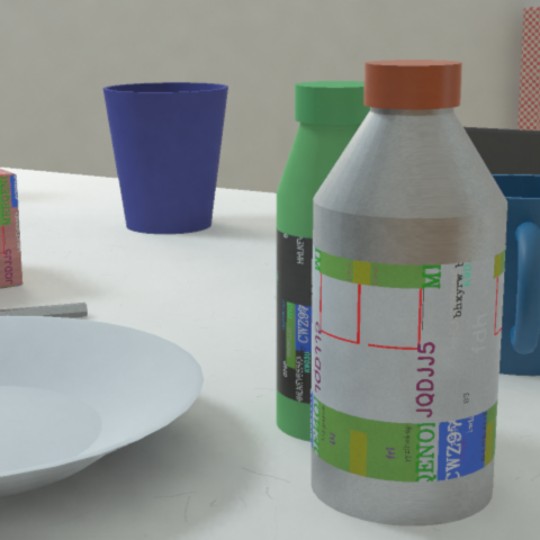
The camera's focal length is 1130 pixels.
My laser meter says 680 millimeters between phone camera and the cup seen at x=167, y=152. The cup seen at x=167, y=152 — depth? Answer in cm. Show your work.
Depth ≈ 68.0 cm (given)
Answer: 68.0 cm
